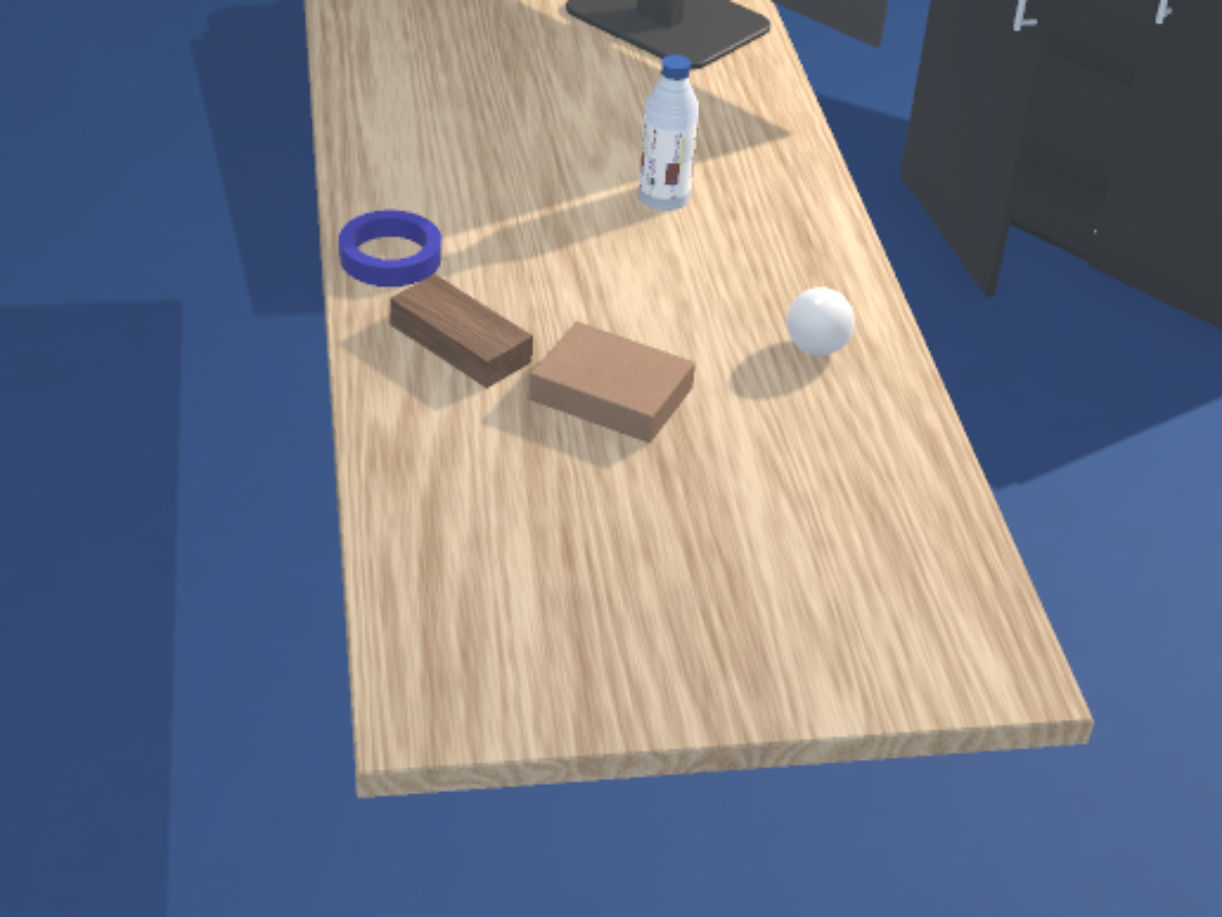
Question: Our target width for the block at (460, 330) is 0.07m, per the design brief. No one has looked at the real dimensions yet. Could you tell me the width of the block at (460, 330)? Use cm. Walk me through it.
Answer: Depth ≈ 196.9 cm
Edges: (443, 357), (478, 303)
Span in the image = sqrt((478 - 443)^2 + (357 - 303)^2) = 64 px
Focal length ≈ 2030 px
True span = depth * span in the image / focal length = 196.9 * 64 / 2030 = 6.2 cm
